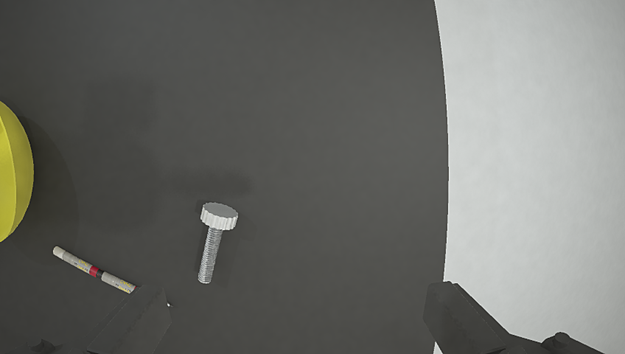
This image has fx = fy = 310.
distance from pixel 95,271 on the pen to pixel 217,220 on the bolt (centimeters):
16
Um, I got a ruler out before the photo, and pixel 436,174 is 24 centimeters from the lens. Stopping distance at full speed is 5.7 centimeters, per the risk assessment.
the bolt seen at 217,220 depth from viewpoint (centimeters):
20.9
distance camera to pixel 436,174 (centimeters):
24
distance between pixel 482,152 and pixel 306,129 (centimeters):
108.8
